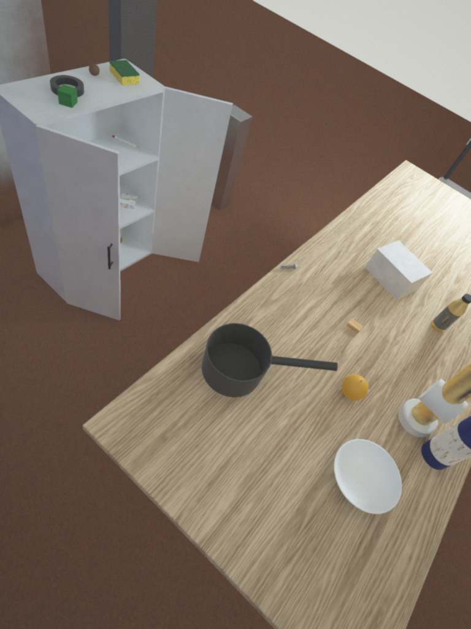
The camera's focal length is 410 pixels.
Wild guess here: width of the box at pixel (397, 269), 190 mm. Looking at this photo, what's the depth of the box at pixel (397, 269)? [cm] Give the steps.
Physical size ≈ 19.4 cm
Endpoints: (377, 249), (417, 289)
Size in pixels = √((417 − 377)² + (289 − 249)²) = 57 px
Distance = focal length × physical size ÷ size in pixels = 410 × 19.4 ÷ 57 = 139.5 cm
